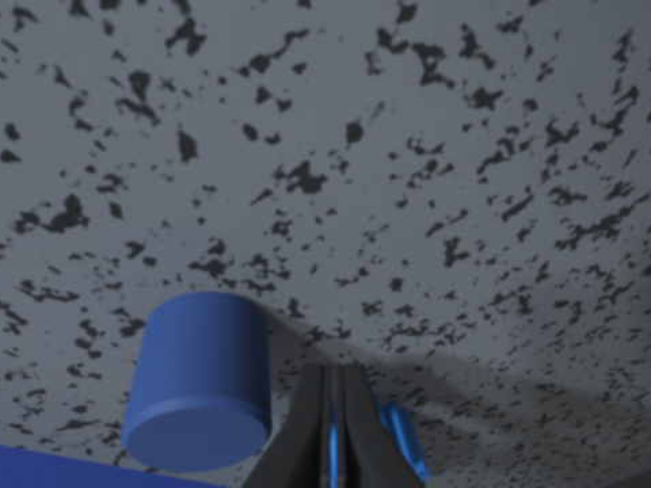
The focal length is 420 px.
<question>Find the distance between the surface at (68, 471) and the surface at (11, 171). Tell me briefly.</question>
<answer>approx 11.3 cm</answer>
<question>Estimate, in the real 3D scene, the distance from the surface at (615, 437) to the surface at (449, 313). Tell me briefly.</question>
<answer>About 16.3 cm.</answer>
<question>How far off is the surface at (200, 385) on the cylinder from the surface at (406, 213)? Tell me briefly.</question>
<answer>My estimate is 5.9 cm.</answer>
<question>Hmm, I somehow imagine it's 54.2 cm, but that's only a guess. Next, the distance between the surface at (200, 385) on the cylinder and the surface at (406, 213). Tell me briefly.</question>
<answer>That's roughly 5.9 cm.</answer>
